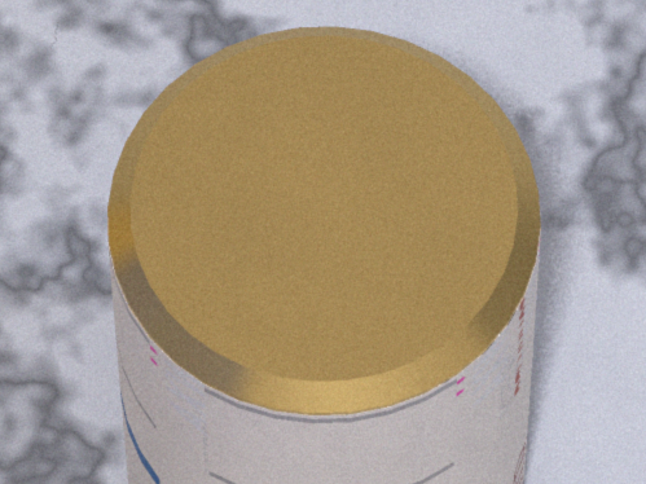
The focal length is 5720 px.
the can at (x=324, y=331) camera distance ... 96.3 cm
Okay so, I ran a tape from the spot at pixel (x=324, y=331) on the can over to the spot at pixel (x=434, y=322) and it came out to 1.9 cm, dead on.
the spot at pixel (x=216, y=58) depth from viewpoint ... 101 cm
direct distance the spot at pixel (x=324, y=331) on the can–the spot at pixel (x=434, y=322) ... 1.9 cm
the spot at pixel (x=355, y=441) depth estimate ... 99.2 cm
